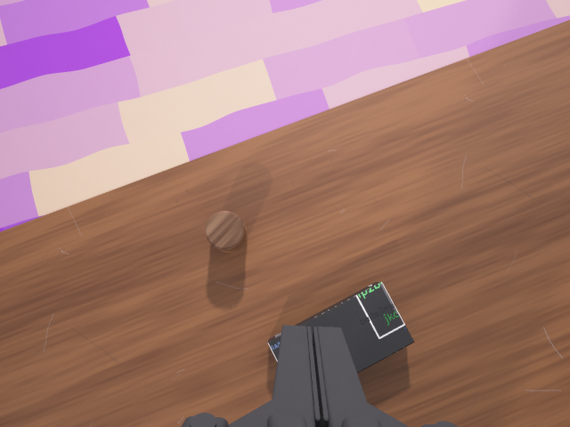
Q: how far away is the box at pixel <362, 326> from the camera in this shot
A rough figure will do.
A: 29 centimeters.
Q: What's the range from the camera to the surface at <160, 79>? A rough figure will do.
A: 34 centimeters.
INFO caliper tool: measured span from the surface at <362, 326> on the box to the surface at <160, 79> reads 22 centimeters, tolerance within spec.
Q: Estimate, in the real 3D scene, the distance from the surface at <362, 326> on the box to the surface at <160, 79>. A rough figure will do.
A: 22 centimeters.
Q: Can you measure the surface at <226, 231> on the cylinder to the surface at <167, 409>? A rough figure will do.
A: 12 centimeters.
